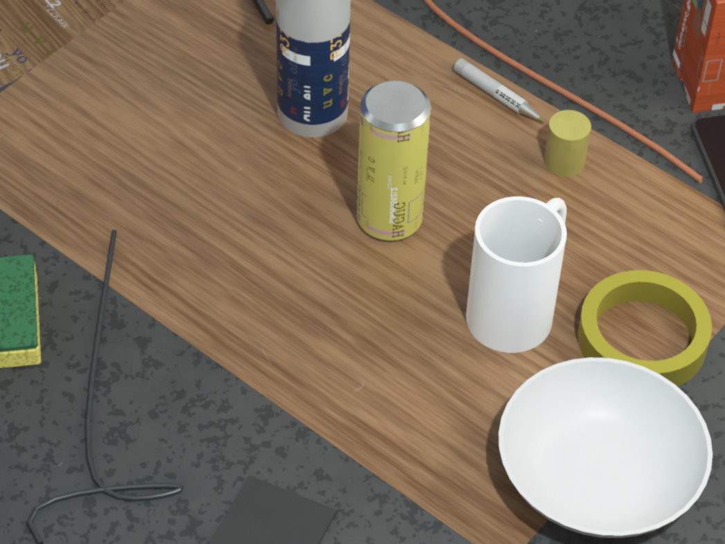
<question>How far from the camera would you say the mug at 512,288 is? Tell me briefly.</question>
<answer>Close to 1.4 m.</answer>
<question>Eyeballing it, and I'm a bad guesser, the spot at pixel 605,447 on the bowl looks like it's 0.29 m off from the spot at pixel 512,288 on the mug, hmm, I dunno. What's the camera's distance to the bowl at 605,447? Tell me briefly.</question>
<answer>I'd estimate 1.4 m.</answer>
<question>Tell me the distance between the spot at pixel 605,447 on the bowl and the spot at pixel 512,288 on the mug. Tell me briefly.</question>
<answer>Around 0.13 m, point to point.</answer>
